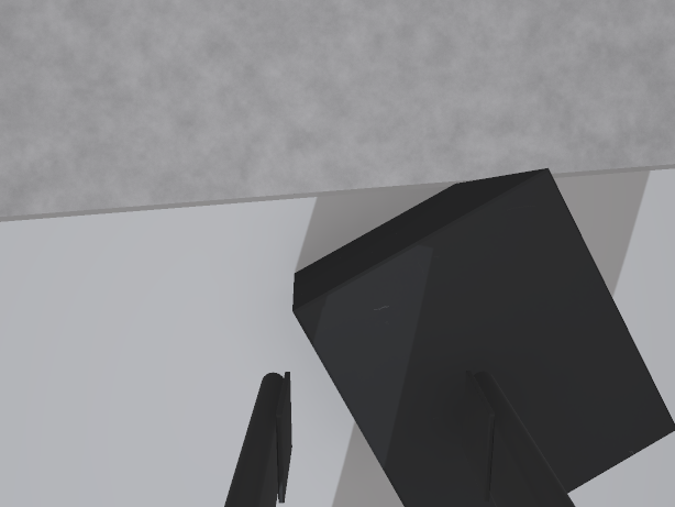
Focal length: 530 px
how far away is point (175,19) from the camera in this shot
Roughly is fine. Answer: The camera depth at point (175,19) is 110 cm.
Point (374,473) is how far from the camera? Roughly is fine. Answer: Point (374,473) has a depth from the camera of 22 cm.
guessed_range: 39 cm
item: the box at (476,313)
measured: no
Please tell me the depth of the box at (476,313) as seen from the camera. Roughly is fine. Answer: The box at (476,313) sits 14 cm from the camera.
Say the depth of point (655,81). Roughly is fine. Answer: In camera coordinates, point (655,81) has a depth of 119 cm.
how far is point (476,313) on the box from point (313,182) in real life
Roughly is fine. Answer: The straight-line distance between point (476,313) on the box and point (313,182) is 103 cm.
